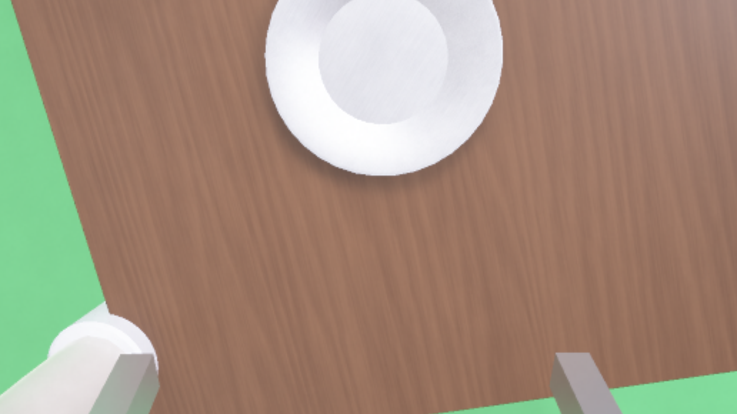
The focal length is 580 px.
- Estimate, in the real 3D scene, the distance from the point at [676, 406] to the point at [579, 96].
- 97.6 cm or so.
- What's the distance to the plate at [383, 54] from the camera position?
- 41.7 cm.
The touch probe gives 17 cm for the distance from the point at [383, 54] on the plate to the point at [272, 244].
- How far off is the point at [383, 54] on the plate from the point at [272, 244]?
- The answer is 17 cm.
